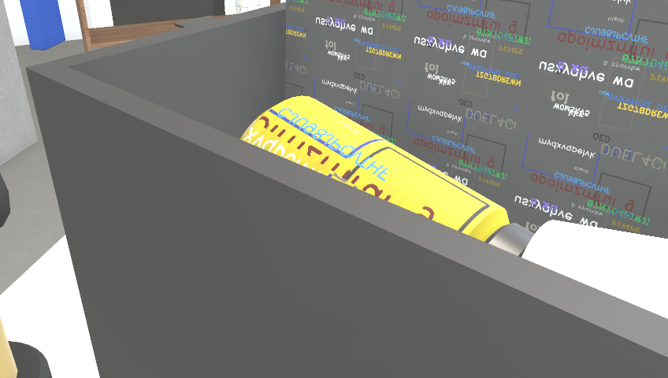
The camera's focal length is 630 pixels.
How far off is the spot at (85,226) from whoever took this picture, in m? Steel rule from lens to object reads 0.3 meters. In camera coordinates, the spot at (85,226) has a depth of 0.3 meters.
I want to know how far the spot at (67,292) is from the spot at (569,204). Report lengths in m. As the crow flies, the spot at (67,292) to the spot at (569,204) is 0.377 meters.
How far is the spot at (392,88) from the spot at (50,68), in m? The segment joining the spot at (392,88) and the spot at (50,68) has a length of 0.163 meters.
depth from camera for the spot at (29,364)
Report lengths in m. The scene depth at the spot at (29,364) is 0.371 meters.
